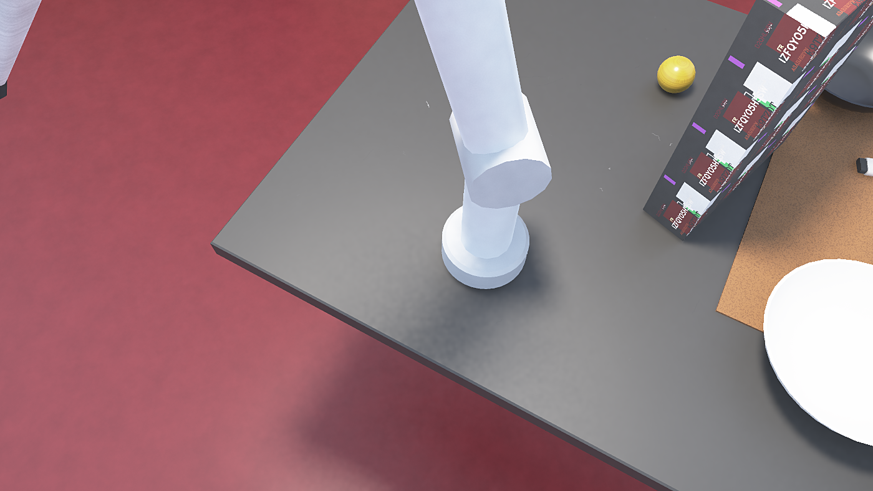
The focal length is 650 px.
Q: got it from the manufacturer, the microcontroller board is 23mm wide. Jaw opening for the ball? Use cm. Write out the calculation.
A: Distance from the camera ~ 76.2 cm
Edges: (657, 74), (694, 74)
Apparent size = 694 - 657 = 37 px
Real size = distance from the camera * apparent size / focal length = 76.2 * 37 / 650 = 4.3 cm
